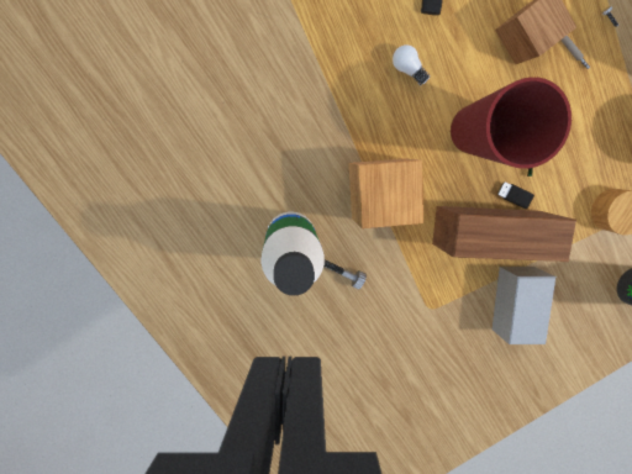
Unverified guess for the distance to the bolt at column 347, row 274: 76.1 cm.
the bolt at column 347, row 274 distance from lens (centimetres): 43.2
